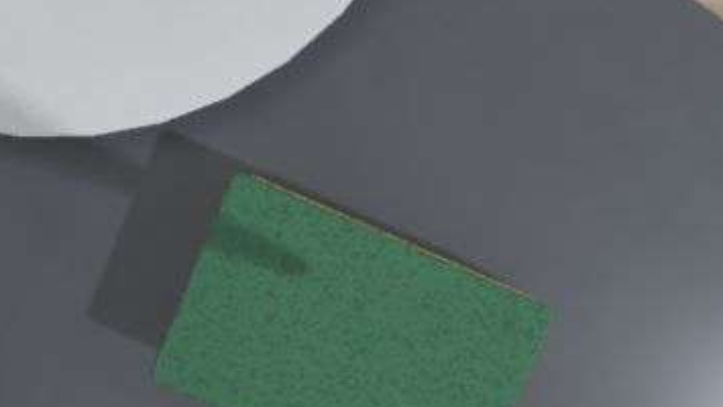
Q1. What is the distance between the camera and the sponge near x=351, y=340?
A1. ~20.7 centimetres

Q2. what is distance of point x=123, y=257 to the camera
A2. ~24 centimetres

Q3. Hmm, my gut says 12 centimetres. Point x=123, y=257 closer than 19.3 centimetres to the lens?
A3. no

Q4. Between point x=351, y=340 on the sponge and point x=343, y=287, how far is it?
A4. ~1.7 centimetres

